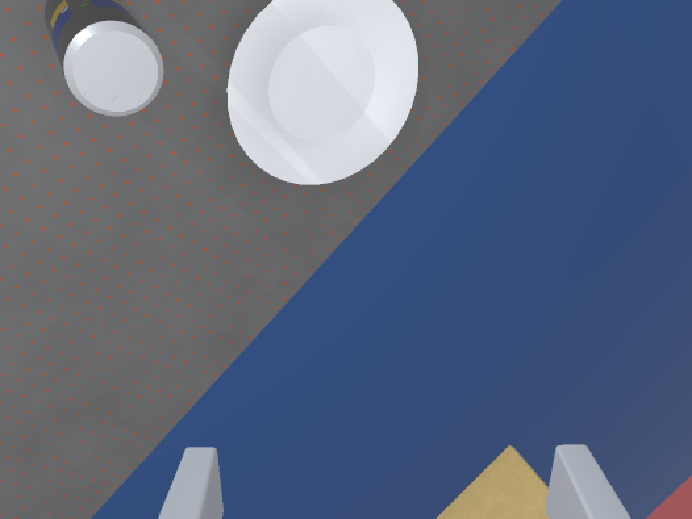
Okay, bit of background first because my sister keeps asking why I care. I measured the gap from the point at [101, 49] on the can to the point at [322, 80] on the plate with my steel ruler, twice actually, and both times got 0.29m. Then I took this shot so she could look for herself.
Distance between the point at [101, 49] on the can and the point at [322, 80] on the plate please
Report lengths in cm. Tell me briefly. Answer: I get 29 centimetres.
